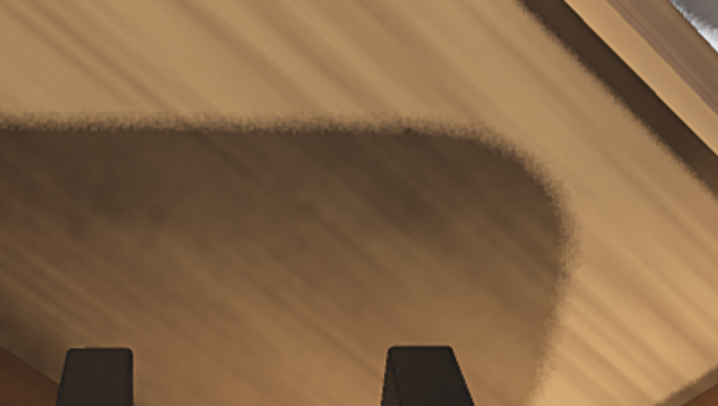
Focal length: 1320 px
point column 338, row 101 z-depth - 14.6 centimetres
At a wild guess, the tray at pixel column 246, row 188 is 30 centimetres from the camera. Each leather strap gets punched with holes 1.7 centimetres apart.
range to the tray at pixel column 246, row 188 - 15.2 centimetres
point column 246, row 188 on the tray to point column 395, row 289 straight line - 2.4 centimetres
